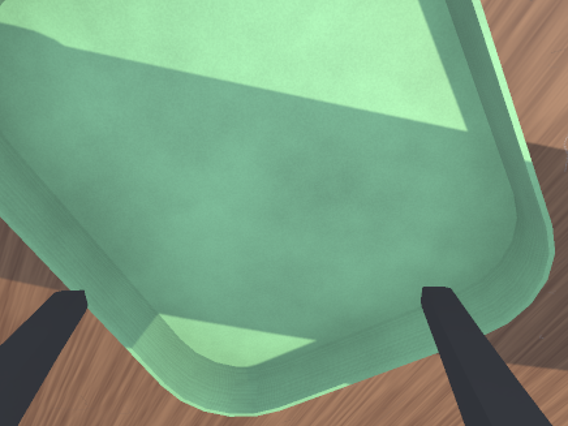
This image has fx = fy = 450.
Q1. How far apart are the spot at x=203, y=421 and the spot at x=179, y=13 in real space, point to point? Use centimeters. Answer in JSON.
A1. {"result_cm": 21.2}

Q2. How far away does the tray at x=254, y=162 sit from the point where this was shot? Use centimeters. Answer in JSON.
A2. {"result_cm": 17.8}

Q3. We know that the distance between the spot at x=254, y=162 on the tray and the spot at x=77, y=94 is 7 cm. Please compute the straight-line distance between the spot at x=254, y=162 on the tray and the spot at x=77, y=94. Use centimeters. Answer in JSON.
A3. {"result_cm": 7}

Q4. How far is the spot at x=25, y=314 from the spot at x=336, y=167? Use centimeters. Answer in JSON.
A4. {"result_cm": 16.9}

